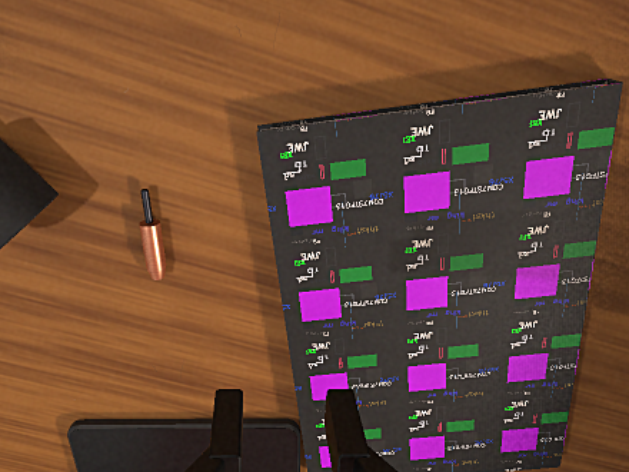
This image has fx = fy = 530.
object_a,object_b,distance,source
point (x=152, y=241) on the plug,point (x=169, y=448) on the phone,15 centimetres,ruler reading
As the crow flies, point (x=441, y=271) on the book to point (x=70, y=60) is 20.7 centimetres.
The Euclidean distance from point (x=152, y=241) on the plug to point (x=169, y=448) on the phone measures 15 centimetres.
